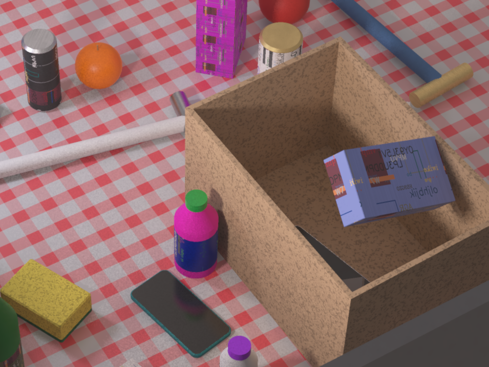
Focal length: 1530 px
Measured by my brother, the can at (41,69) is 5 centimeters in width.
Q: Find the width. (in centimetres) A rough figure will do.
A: 5 centimeters
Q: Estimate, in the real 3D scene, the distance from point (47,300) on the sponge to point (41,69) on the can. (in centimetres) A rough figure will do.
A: Approx. 38 centimeters
